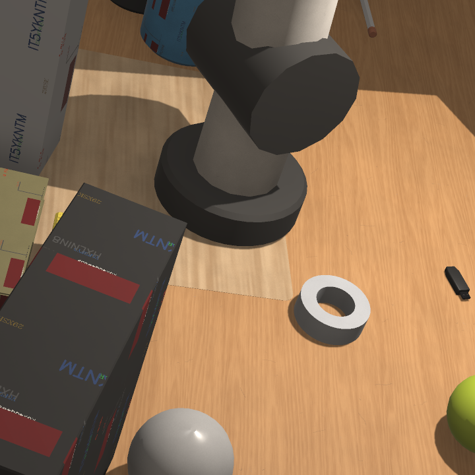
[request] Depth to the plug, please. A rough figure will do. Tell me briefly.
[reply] The plug sits 38 inches from the camera.
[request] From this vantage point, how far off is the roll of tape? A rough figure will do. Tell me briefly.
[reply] The distance from the camera to the roll of tape is 34 inches.
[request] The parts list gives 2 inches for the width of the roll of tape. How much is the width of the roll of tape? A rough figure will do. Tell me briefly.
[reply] The roll of tape has a width of 2 inches.
